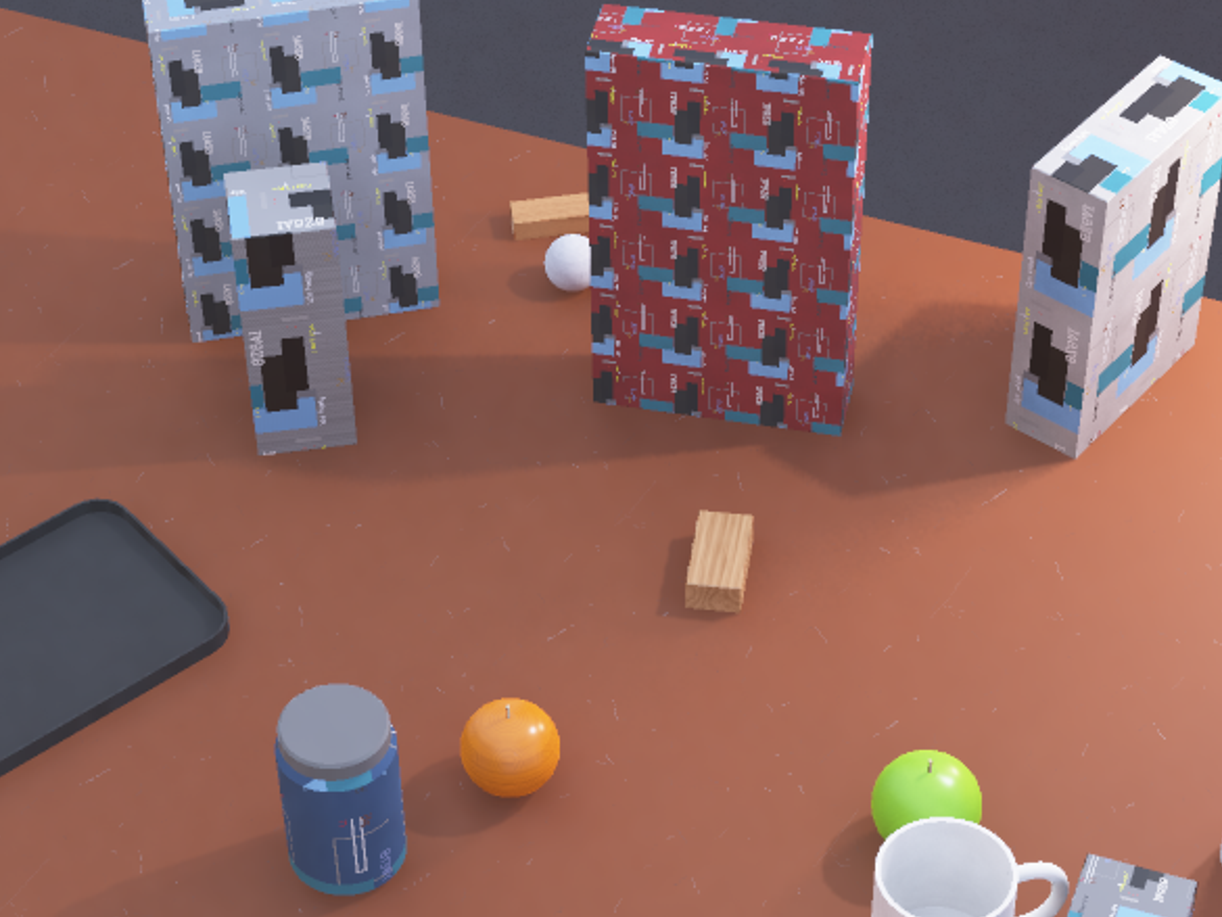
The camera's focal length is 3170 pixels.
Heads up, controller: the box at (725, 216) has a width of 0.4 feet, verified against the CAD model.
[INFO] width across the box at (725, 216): 0.4 feet.
